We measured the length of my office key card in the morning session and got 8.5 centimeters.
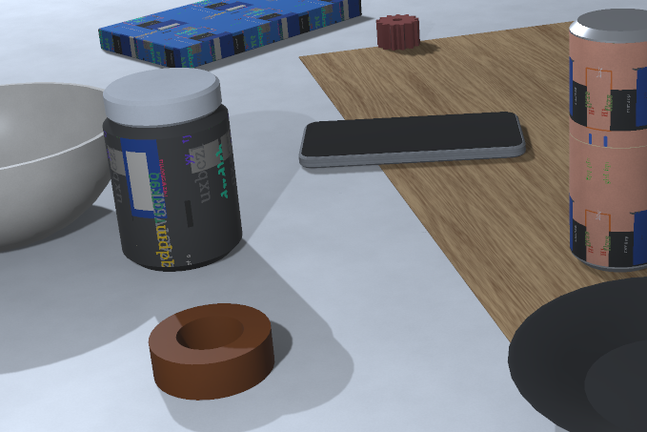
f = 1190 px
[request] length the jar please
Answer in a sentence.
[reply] It's about 11.5 centimeters long.
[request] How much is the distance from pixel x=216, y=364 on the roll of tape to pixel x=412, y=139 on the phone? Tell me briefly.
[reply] ~31.5 centimeters
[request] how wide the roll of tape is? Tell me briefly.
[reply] Roughly 5.5 centimeters.
